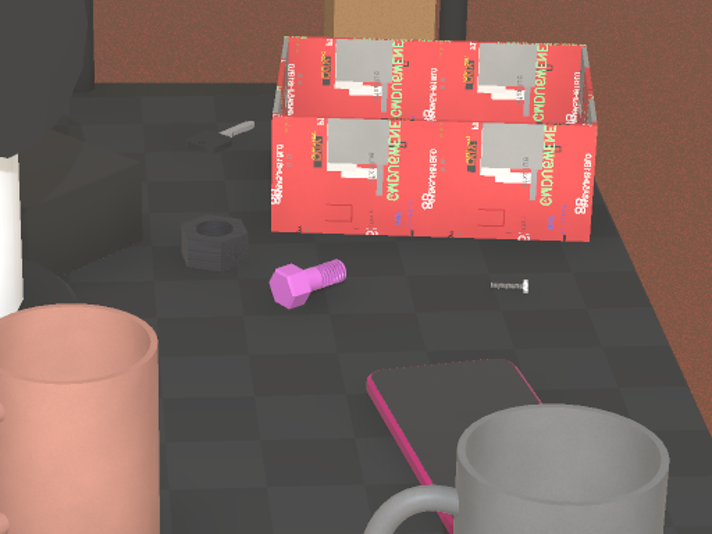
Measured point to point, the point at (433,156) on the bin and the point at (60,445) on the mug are 397 mm apart.
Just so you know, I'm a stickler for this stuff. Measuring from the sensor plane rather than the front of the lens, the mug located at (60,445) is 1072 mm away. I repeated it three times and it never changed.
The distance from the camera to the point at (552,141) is 1405 mm.
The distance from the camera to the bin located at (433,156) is 1411 mm.
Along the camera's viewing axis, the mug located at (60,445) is 1072 mm out.
